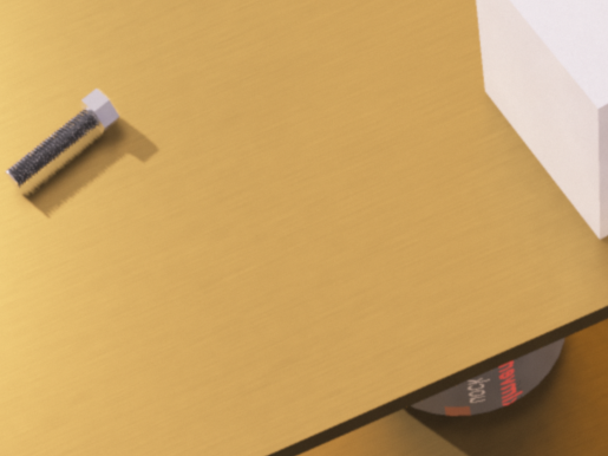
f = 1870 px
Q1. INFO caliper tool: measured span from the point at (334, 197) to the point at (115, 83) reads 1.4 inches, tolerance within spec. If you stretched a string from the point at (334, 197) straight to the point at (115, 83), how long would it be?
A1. It comes to 1.4 inches.

